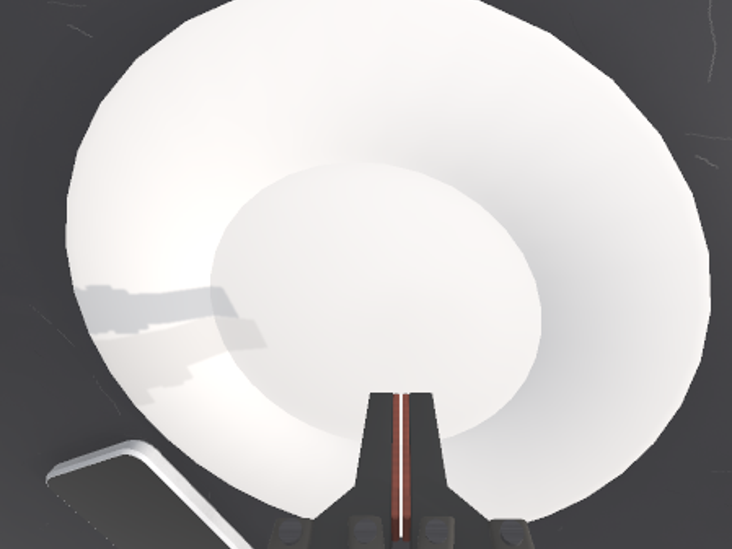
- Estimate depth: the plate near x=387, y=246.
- 13.9 cm
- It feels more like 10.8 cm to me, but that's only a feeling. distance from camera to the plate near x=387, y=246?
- 13.9 cm
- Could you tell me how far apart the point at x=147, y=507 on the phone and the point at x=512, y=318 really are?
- 20.4 cm
